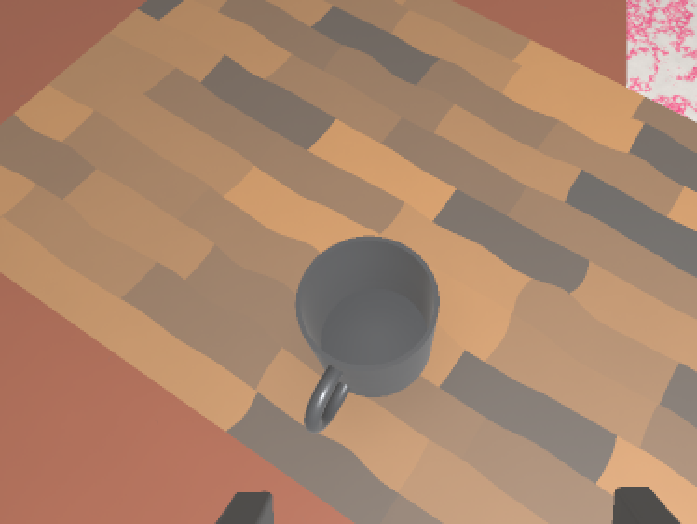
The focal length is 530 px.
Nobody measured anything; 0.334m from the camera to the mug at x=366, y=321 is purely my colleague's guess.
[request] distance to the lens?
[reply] 0.392m
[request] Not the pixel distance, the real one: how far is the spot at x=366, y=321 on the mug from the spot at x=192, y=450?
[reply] 0.144m
